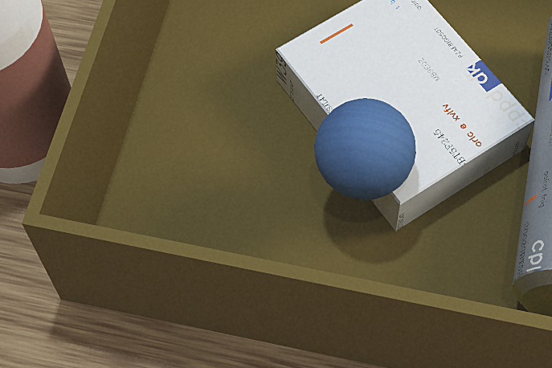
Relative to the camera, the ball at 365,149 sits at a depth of 434 millimetres.
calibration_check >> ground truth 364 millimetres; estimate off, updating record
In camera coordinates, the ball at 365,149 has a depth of 364 millimetres.
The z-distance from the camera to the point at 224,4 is 455 millimetres.
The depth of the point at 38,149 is 408 millimetres.
